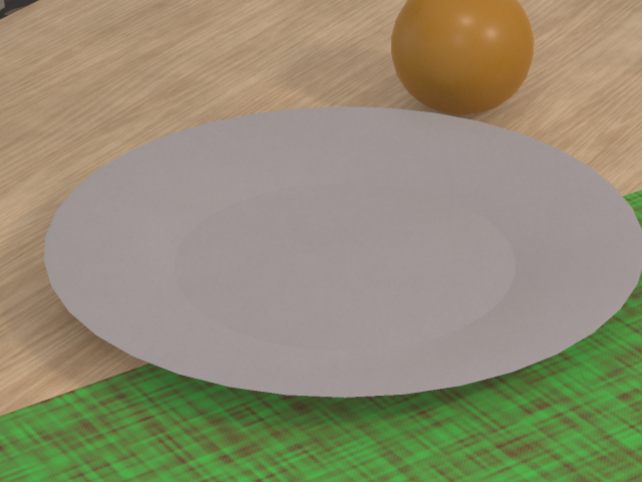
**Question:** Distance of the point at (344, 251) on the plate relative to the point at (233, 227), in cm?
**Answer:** approx. 5.3 centimeters

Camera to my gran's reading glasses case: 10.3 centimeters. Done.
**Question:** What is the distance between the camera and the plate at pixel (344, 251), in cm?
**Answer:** approx. 89.5 centimeters

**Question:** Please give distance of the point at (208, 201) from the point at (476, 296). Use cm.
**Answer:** approx. 13.9 centimeters

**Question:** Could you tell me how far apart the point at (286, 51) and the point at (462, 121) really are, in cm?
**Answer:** approx. 14.7 centimeters

